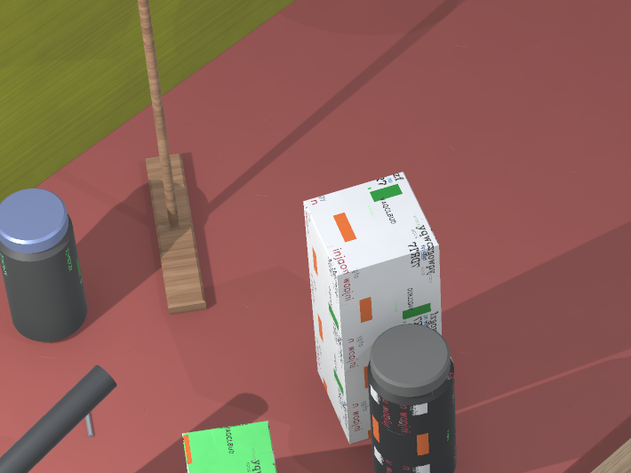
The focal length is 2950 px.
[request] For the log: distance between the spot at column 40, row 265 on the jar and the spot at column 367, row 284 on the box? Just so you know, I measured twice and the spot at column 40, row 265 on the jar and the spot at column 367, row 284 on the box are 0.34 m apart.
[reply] 0.34 m
